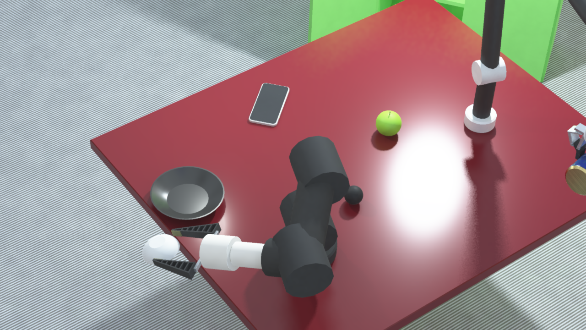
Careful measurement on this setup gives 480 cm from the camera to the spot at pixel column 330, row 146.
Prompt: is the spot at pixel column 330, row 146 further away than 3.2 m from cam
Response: yep

